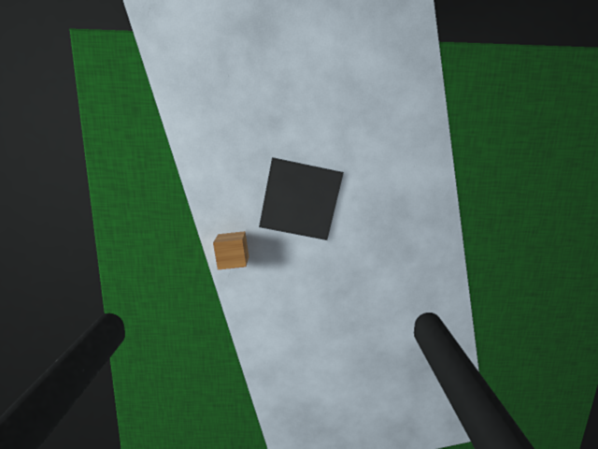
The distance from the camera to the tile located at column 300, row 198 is 383 millimetres.
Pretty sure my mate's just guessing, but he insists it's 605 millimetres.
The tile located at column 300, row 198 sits 383 millimetres from the camera.
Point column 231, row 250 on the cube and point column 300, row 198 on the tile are 86 millimetres apart.
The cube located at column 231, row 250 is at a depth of 368 millimetres.
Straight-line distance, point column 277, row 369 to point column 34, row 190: 1107 millimetres.
